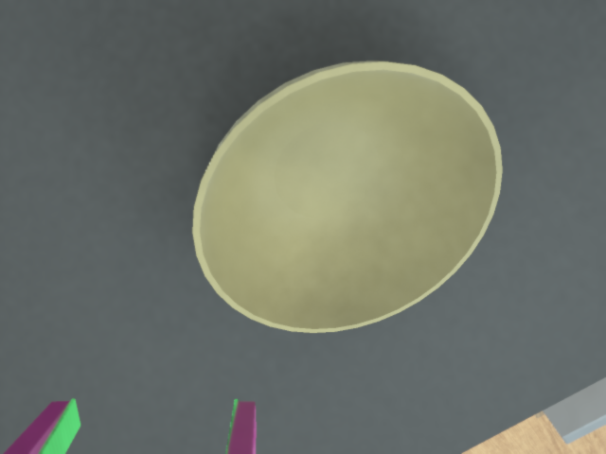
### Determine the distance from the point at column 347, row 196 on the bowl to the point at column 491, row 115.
9 centimeters

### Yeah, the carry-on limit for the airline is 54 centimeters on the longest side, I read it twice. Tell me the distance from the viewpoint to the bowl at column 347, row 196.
27 centimeters

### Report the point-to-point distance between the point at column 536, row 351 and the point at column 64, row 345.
39 centimeters

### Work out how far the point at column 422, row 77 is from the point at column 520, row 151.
13 centimeters

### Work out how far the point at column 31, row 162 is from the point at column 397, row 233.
20 centimeters

